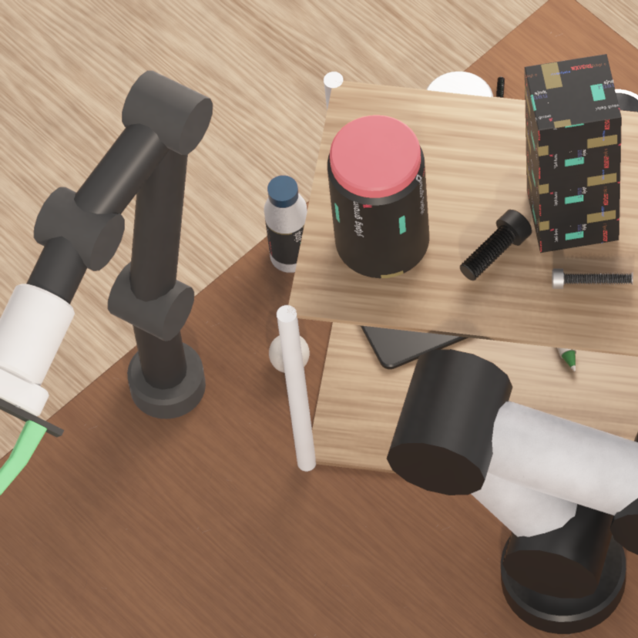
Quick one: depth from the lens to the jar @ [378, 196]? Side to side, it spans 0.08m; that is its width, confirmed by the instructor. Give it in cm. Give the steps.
Real size ≈ 8.0 cm (given)
Edge pixels: (331, 199), (426, 193)
Size in the image = sqrt((426 - 331)^2 + (199 - 193)^2) = 95 px
Focal length ≈ 3580 px
Depth = focal length * real size / size in the image = 3580 * 8.0 / 95 = 301.5 cm
